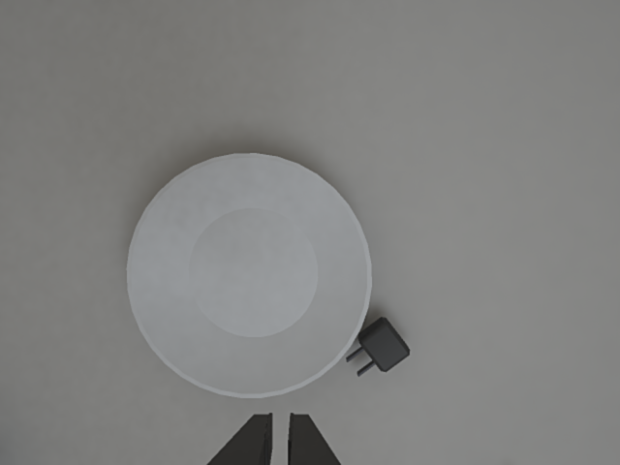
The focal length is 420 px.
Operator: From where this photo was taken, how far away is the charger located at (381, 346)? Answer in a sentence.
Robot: It's 28.3 centimeters away.
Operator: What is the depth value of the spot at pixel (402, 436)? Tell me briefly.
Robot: About 30.4 centimeters from the camera.
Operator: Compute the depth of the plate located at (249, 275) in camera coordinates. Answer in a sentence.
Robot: It's roughly 29.8 centimeters from the lens.
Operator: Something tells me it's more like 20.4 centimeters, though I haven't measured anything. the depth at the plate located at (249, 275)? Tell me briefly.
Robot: Looks like 29.8 centimeters.
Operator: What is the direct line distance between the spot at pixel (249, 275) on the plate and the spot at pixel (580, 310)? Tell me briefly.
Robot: Close to 23.5 centimeters.
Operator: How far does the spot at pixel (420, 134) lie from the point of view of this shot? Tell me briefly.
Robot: Around 29.2 centimeters.
